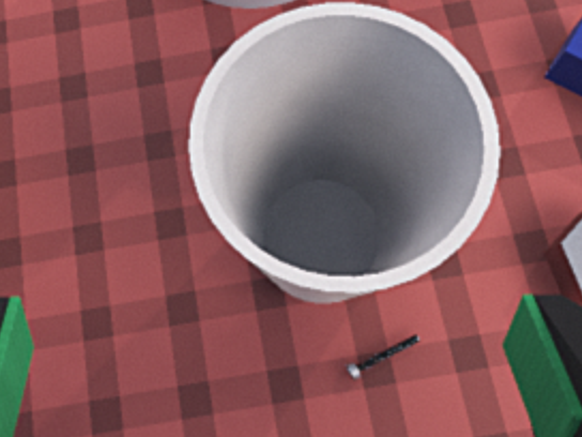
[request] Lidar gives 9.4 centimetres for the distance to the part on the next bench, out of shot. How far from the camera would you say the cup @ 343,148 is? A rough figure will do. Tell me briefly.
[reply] Estimated at 23 centimetres.
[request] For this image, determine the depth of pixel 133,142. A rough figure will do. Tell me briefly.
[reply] Maybe 26 centimetres.
